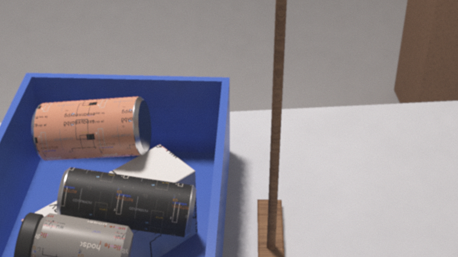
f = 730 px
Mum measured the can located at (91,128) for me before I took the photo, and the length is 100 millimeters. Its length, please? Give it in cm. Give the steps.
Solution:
Actual span = 10.0 cm (from the question)
No estimate is needed, so the answer is 10.0 cm.
